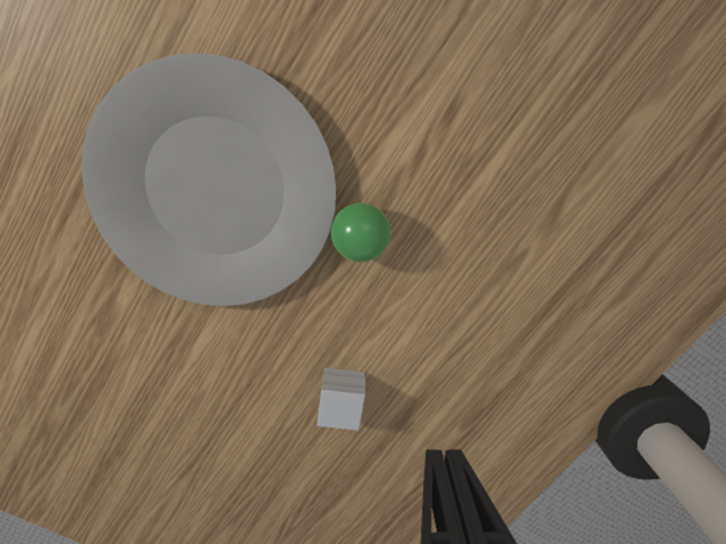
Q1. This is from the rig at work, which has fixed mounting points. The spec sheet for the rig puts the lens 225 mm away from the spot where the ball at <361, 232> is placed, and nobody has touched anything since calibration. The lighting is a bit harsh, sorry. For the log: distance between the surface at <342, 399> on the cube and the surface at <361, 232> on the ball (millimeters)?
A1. 102

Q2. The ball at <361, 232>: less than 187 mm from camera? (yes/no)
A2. No.

